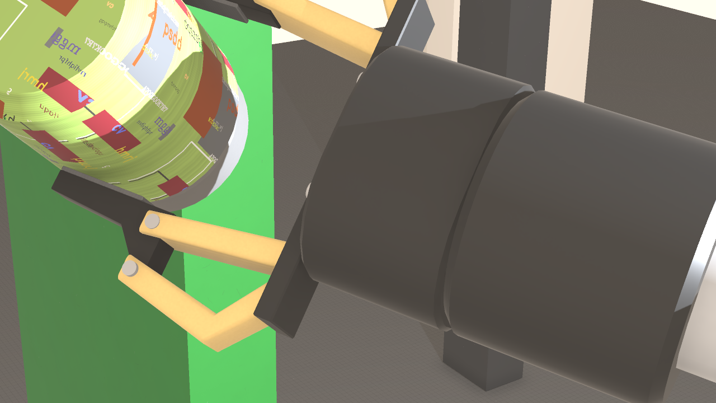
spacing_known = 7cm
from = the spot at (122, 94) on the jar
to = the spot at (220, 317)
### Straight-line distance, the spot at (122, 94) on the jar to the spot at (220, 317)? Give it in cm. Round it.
7cm

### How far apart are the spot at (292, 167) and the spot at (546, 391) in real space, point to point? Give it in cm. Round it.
154cm

